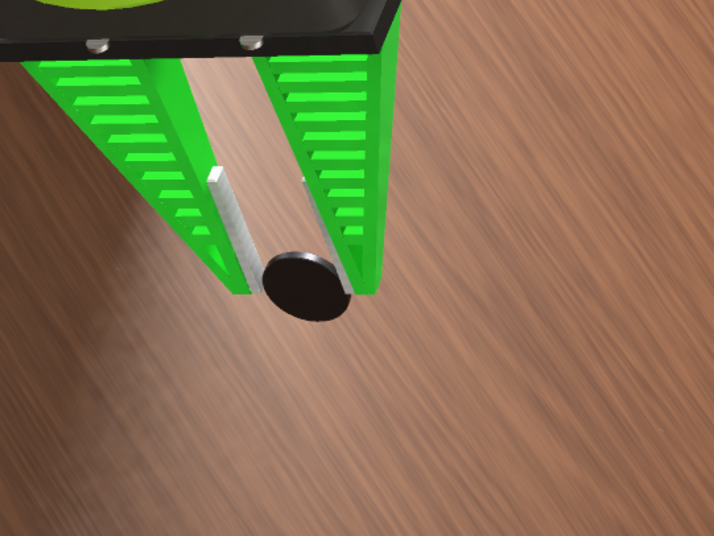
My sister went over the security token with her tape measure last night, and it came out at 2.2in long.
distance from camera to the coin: 36in
